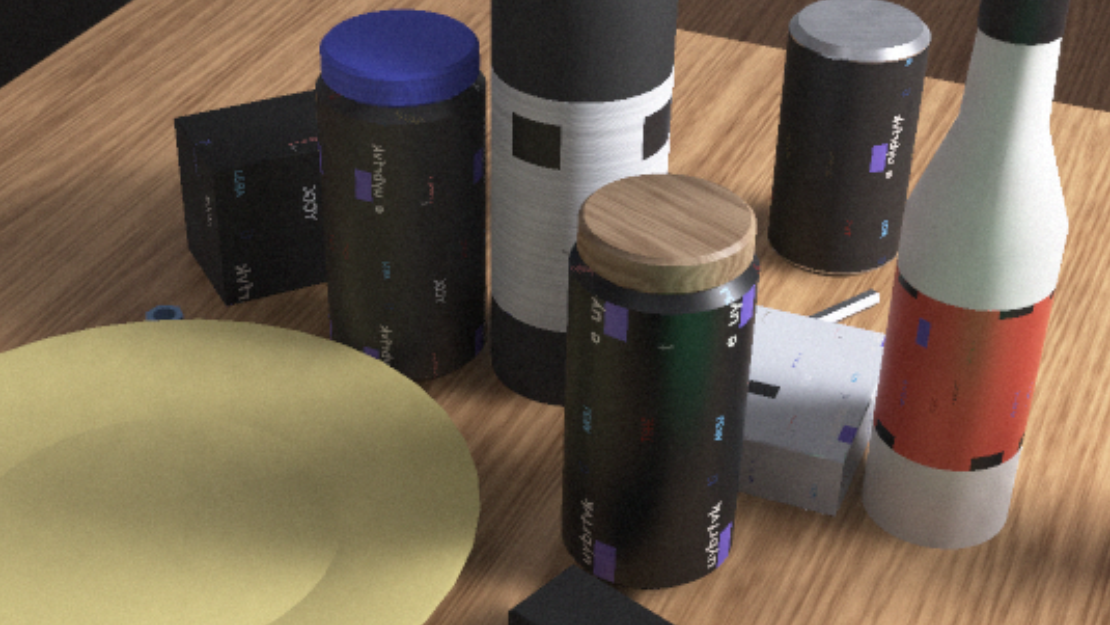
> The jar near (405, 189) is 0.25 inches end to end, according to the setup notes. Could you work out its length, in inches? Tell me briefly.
It looks closer to 6.2 inches, so I'd double-check that 0.25 inches.
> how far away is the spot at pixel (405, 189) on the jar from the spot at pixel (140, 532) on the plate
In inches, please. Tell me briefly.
That's roughly 7.1 inches.
